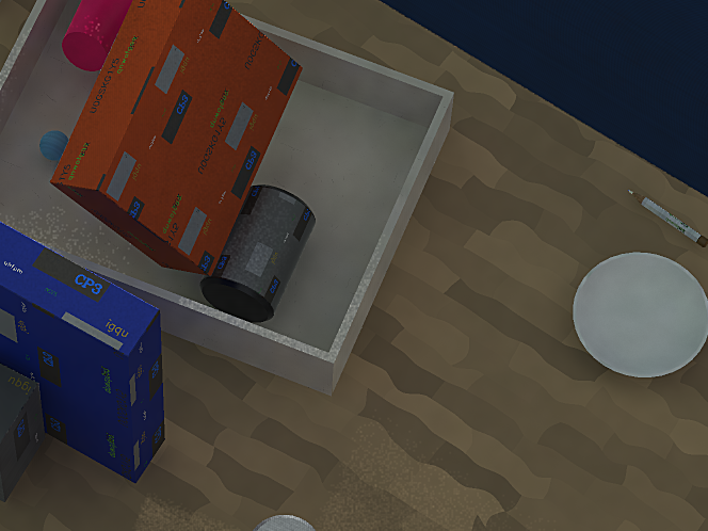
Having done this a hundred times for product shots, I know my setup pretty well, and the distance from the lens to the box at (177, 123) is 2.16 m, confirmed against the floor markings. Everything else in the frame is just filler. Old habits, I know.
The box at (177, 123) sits 2.16 m from the camera.
